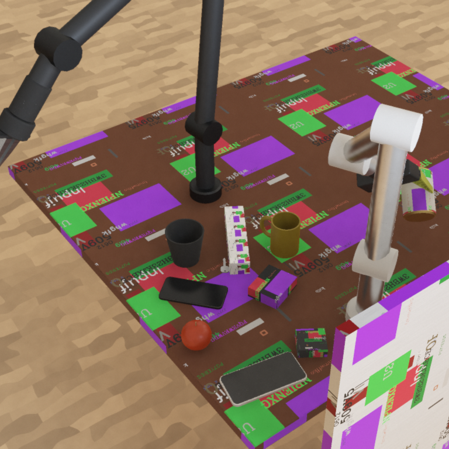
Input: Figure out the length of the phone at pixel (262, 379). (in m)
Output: My estimate is 0.16 m.
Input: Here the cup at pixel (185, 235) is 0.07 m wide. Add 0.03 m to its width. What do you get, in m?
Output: Going by the figure you gave, it's 0.1 m.
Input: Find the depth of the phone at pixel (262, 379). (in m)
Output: 1.5 m.
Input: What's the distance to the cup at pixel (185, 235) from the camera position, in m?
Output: The camera is 1.75 m from the cup at pixel (185, 235).
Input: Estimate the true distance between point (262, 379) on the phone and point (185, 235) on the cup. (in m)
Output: Straight line: 0.4 m.
